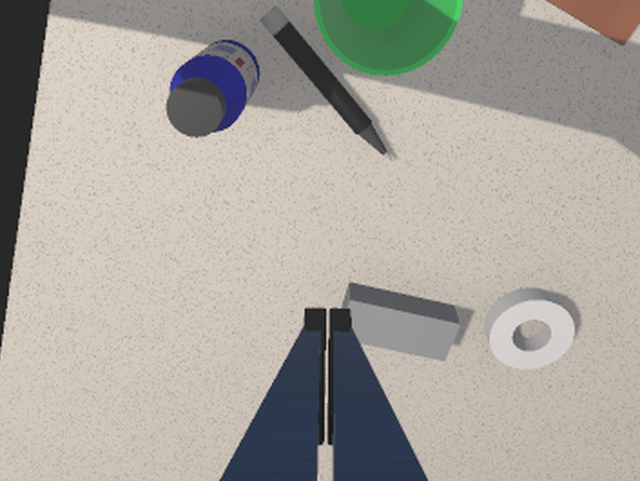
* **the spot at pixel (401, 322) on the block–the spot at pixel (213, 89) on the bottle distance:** 25 cm
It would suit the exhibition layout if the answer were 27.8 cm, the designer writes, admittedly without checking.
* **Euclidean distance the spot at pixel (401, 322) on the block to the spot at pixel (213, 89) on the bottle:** 25 cm
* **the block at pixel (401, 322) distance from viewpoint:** 46.8 cm
